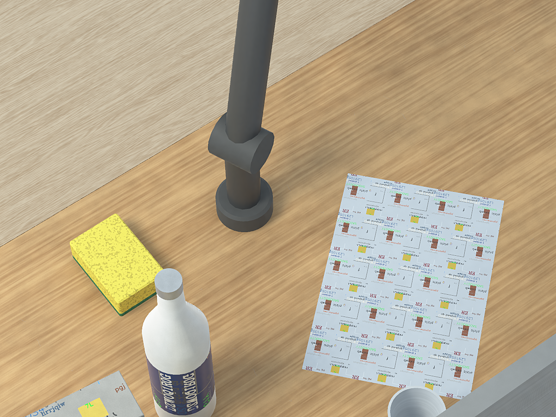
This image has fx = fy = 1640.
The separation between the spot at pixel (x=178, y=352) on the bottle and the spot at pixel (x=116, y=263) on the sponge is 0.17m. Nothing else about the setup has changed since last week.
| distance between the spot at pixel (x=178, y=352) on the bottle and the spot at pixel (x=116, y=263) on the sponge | 0.17m |
